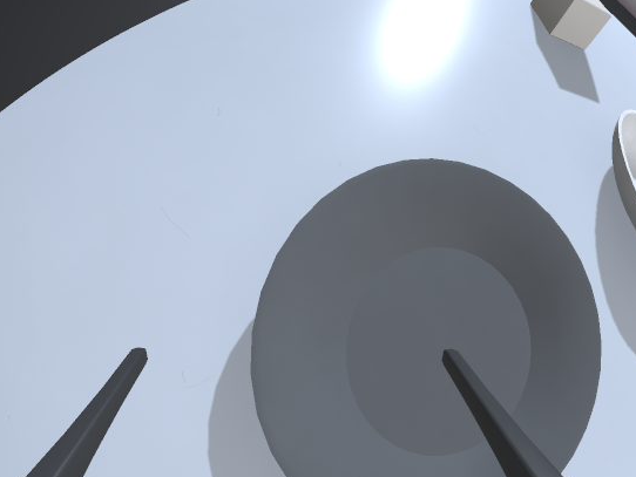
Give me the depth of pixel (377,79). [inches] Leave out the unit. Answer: 7
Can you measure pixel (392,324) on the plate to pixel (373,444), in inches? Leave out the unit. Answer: 1.8
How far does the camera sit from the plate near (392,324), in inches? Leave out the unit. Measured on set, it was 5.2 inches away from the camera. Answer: 5.2
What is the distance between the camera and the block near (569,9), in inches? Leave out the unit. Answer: 8.2
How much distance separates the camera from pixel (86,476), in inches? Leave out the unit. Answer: 3.8
